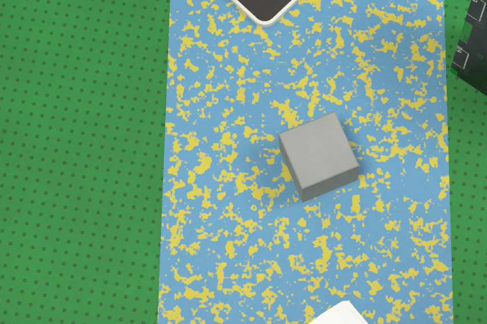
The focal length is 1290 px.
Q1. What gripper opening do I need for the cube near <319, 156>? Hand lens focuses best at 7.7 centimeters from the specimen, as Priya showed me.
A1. 4.6 centimeters

